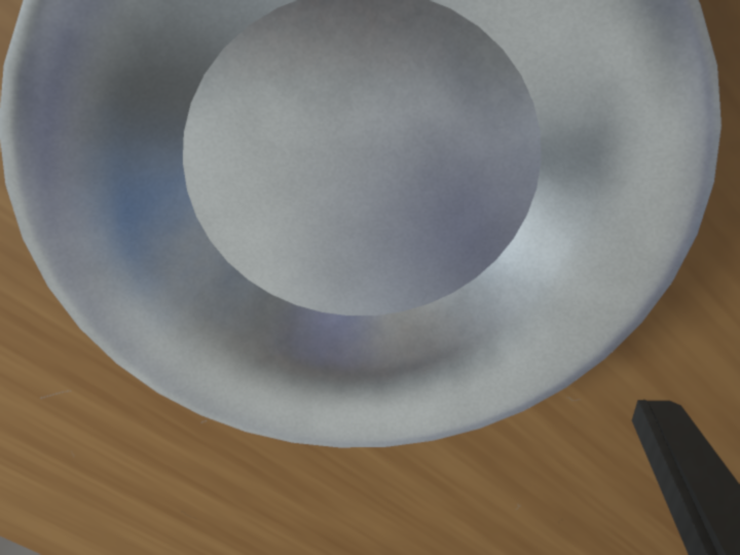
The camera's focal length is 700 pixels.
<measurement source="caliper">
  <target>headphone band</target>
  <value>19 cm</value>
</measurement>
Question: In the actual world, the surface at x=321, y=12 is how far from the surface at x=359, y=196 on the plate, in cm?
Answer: 4.2

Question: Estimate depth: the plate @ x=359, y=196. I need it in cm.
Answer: 16.5

